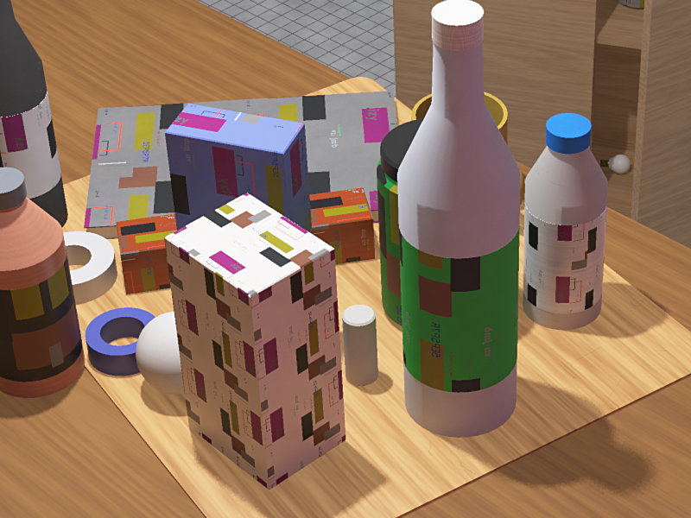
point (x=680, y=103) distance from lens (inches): 88
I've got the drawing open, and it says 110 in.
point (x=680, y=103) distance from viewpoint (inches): 110
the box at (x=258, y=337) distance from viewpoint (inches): 54
